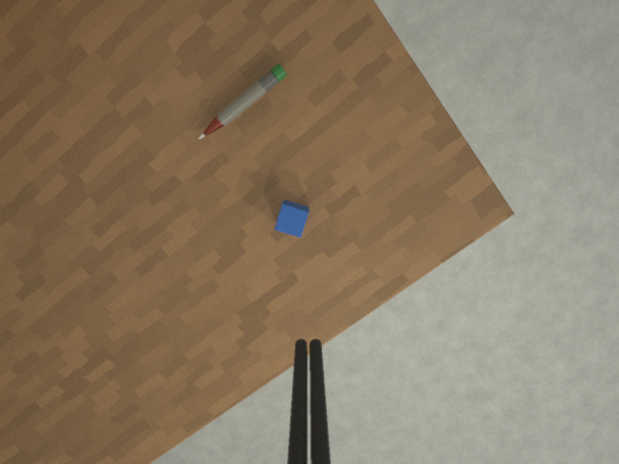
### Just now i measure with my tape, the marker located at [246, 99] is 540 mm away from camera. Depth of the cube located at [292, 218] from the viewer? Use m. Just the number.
0.559

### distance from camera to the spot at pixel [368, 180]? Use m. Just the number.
0.586

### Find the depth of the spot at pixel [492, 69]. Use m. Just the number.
1.765

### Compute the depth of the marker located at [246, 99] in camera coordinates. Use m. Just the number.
0.54

